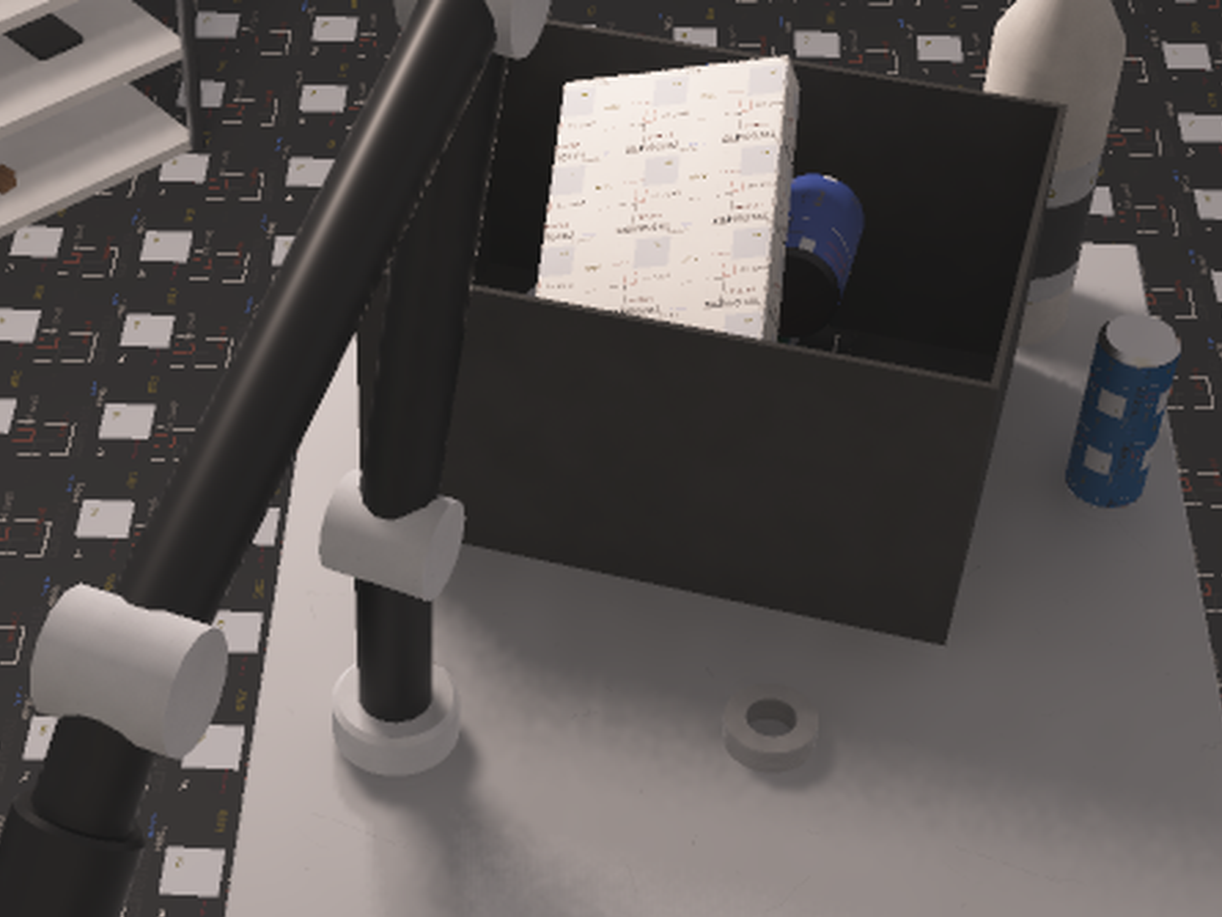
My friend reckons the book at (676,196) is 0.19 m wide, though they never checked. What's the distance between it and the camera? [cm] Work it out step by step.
Actual size ~ 16.2 cm
Opposite edges: (556, 168), (790, 200)
Size in pixels = sqrt((790 - 556)**2 + (200 - 168)**2) = 236 px
Focal length ~ 2590 px
Distance from the camera = focal length * actual size / size in pixels = 2590 * 16.2 / 236 = 177.8 cm
